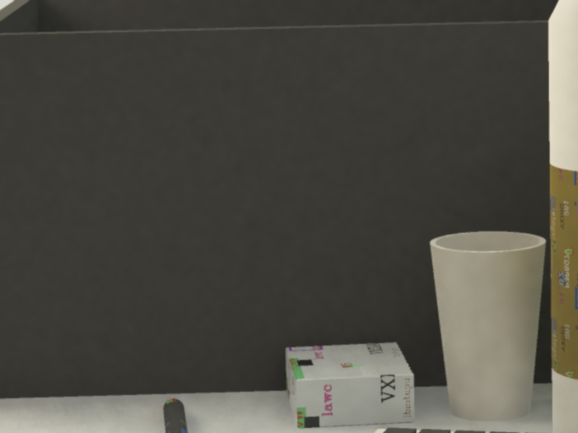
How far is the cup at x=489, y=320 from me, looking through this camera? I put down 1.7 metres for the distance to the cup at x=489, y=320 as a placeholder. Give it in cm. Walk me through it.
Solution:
Actual size ≈ 11.5 cm
Edges: (487, 231), (487, 421)
Apparent size = 421 - 231 = 190 px
Focal length ≈ 2520 px
Depth = focal length × actual size / apparent size = 2520 × 11.5 / 190 = 152.5 cm
